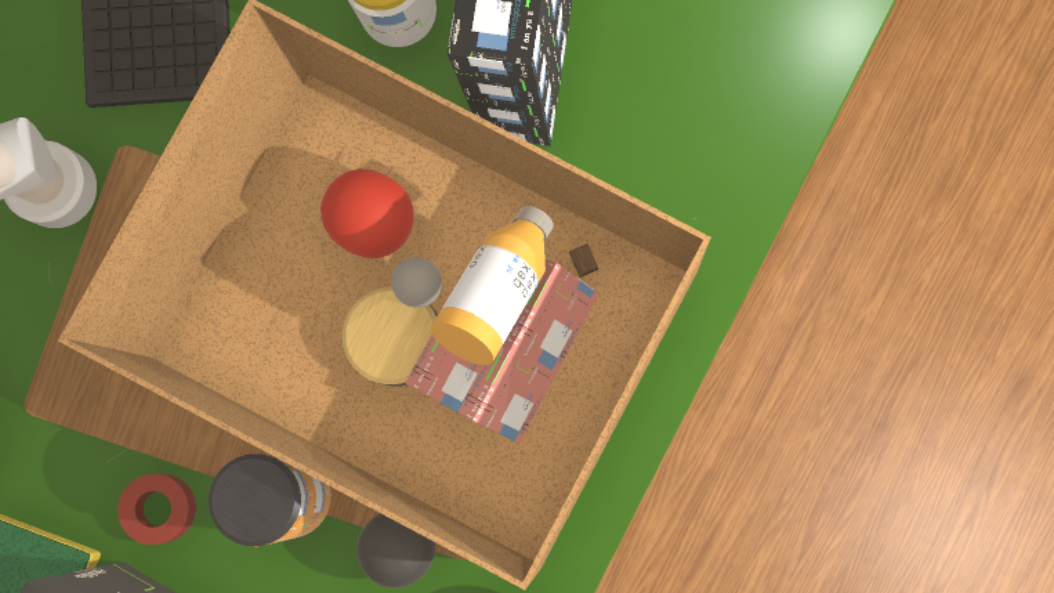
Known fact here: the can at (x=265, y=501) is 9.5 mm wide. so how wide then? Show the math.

9.5 mm can't be right, so I'll go by the picture.
Depth ≈ 98.6 cm
Edges: (215, 478), (313, 530)
Size in the image = √((313 - 215)² + (530 - 478)²) = 111 px
Focal length ≈ 1200 px
Physical size = depth · size in the image / focal length = 98.6 · 111 / 1200 = 9.1 cm
